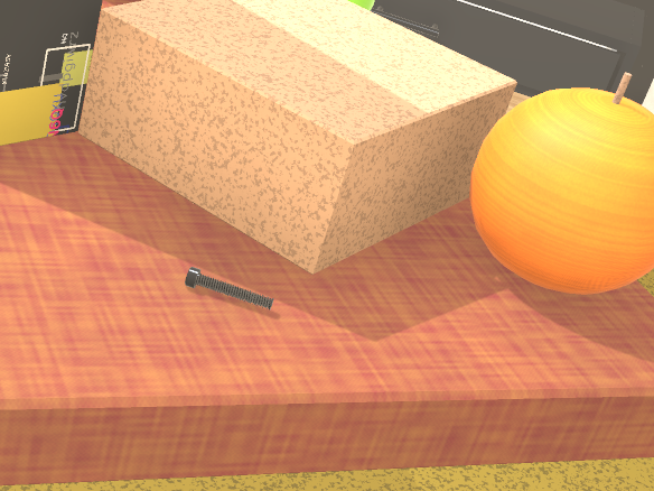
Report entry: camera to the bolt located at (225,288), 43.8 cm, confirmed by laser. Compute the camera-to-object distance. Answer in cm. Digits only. 43.8
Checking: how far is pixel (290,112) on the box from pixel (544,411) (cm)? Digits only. 13.5
